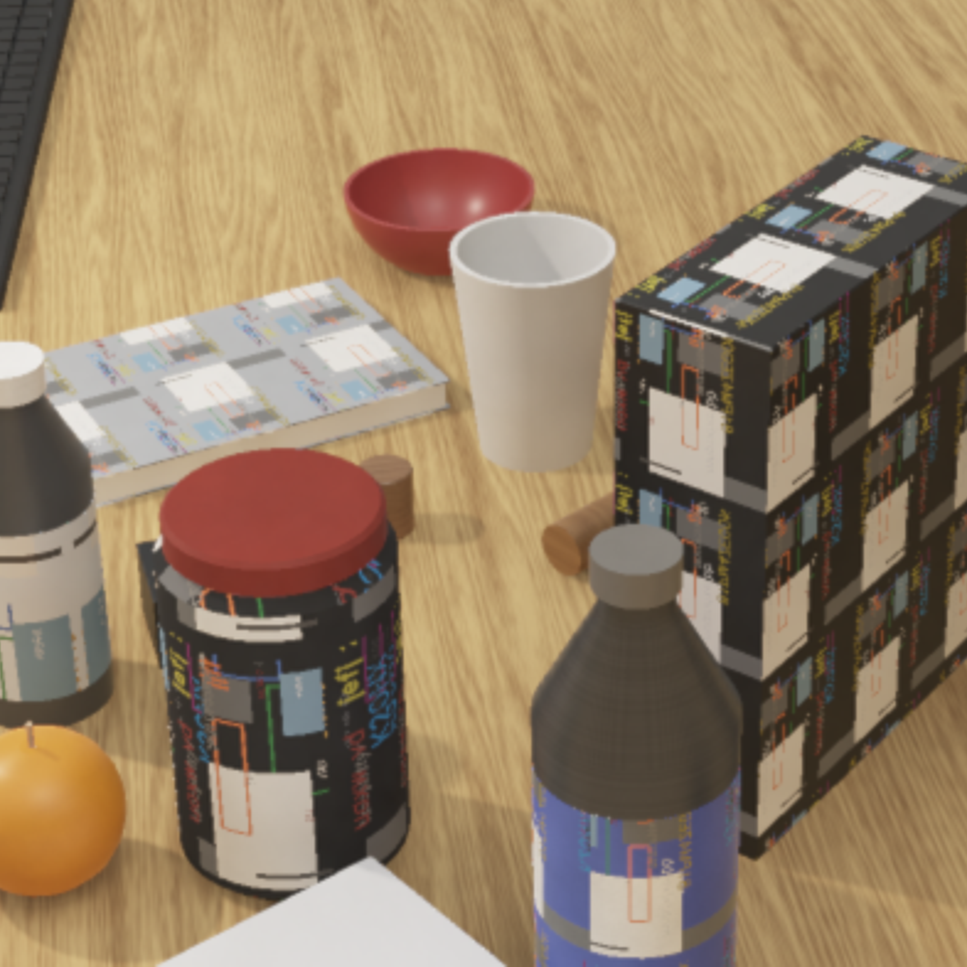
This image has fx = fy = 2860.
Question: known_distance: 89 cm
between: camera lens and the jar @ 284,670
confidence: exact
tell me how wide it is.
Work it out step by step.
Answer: Depth: about 89.0 cm (your figure)
Edge pixels: (165, 681), (401, 666)
Apparent size = sqrt((401 - 165)^2 + (681 - 666)^2) = 236 px
Physical size = depth * apparent size / focal length = 89.0 * 236 / 2860 = 7.3 cm
